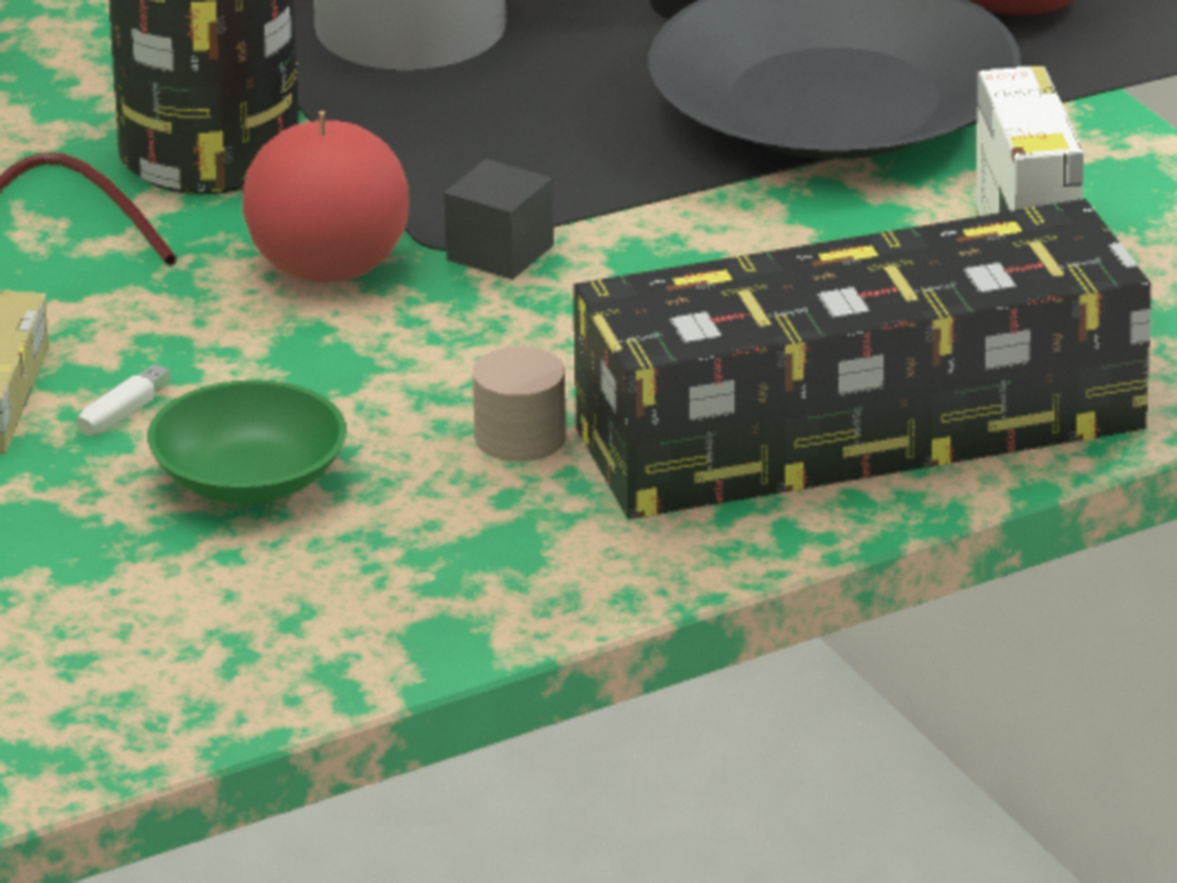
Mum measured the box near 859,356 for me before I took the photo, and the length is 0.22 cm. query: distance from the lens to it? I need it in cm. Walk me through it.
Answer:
0.22 cm can't be right, so I'll go by the picture.
Physical size ≈ 22.4 cm
Opposite edges: (575, 405), (1148, 310)
Size in pixels = √((1148 − 575)² + (405 − 310)²) = 581 px
Focal length ≈ 5790 px
Distance = focal length × physical size / size in pixels = 5790 × 22.4 / 581 = 223.2 cm
